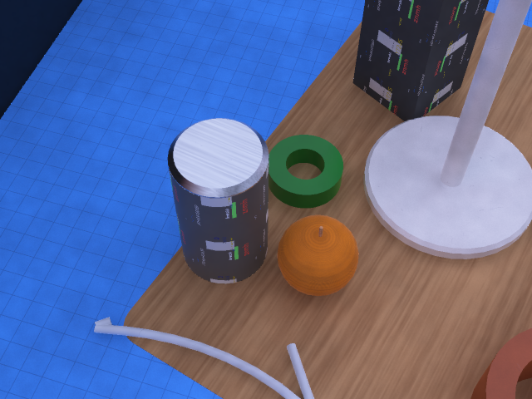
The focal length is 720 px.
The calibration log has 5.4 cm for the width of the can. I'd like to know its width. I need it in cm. 5.4 cm
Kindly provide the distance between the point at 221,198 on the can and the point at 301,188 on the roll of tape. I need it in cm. 11.8 cm
